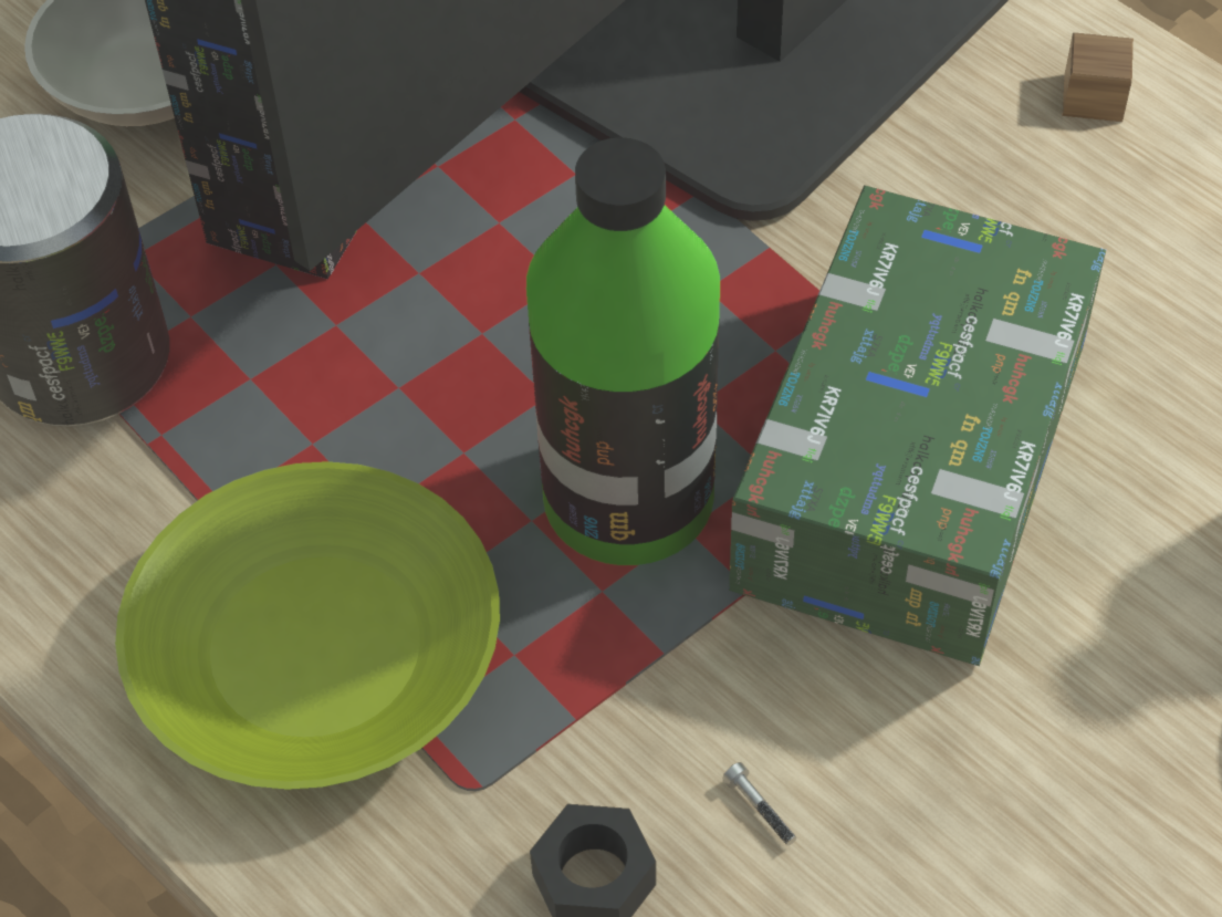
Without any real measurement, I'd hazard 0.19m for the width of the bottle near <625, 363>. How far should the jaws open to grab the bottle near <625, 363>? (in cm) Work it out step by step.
Distance: about 80.8 cm
Opposite edges: (531, 351), (718, 351)
Apparent size = 718 - 531 = 187 px
Focal length: about 2290 px
True size = distance * apparent size / focal length = 80.8 * 187 / 2290 = 6.6 cm
